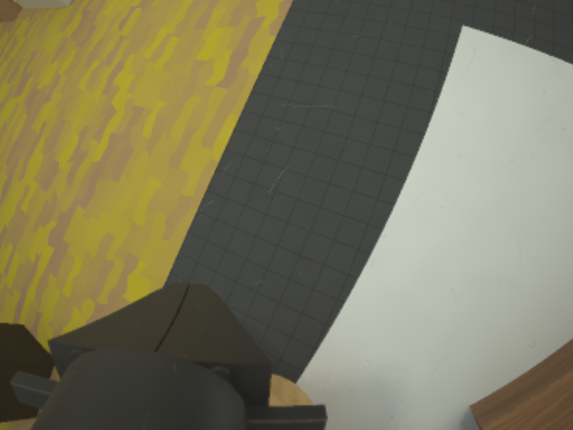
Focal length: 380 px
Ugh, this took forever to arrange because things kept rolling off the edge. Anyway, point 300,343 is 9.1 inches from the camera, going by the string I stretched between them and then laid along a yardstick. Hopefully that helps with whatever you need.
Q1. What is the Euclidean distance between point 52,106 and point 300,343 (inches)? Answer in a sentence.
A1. From point 52,106 to point 300,343 it is 72.9 inches.

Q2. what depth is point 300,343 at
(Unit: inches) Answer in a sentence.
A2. In camera coordinates, point 300,343 has a depth of 9.1 inches.

